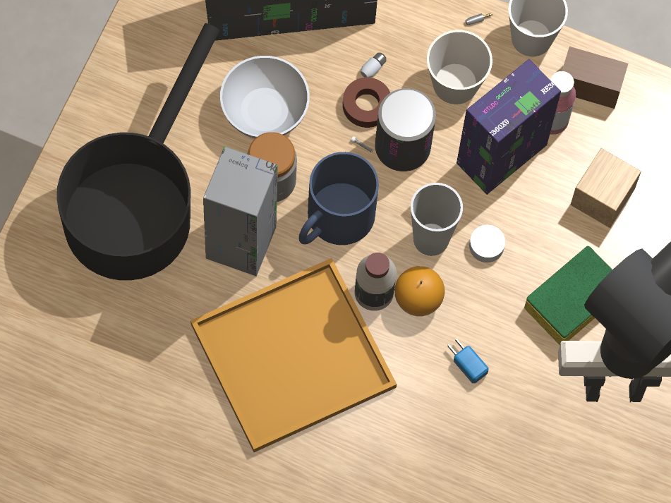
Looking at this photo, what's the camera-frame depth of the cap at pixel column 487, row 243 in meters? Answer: ~3.49 m
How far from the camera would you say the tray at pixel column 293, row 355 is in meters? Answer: ~3.44 m
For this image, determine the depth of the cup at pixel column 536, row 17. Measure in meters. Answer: ~3.61 m
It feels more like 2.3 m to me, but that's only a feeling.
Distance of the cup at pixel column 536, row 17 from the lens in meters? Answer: ~3.61 m
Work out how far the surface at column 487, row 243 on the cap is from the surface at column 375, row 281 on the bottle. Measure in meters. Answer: ~0.18 m
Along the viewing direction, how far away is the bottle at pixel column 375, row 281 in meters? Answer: ~3.39 m
